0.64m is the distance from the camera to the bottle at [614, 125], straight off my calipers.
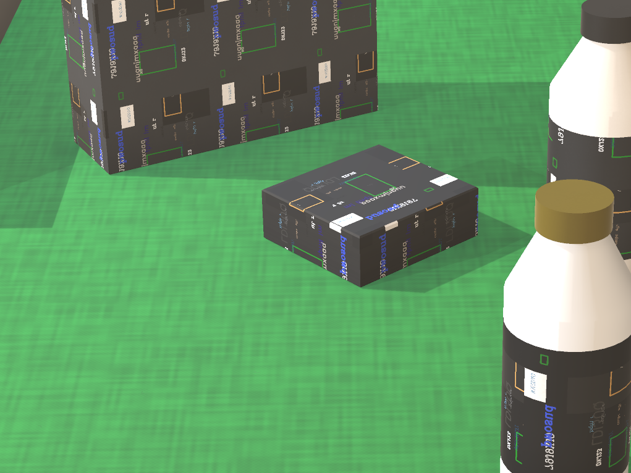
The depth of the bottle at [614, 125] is 0.64m.
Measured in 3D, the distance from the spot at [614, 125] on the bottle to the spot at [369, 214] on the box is 0.1m.
